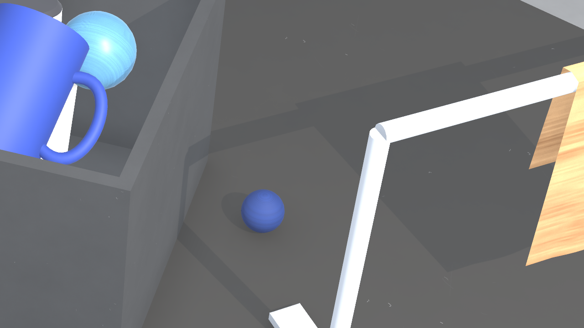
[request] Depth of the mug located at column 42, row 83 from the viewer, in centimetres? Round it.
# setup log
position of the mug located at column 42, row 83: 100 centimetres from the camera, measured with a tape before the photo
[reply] 100 centimetres
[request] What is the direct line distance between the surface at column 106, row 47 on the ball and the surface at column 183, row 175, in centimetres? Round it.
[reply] approx. 13 centimetres
